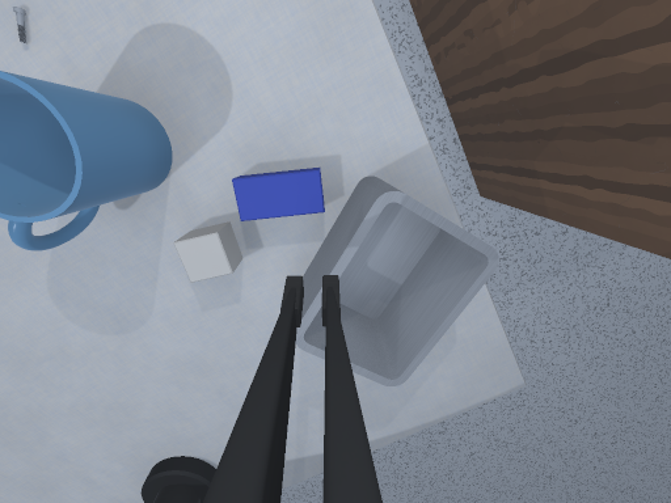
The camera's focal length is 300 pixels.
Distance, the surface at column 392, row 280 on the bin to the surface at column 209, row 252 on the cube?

That's roughly 169 mm.

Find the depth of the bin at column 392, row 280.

It's roughly 293 mm from the lens.

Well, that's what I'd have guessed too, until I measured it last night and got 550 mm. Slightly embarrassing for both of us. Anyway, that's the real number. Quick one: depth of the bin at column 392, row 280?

Depth: 550 mm.

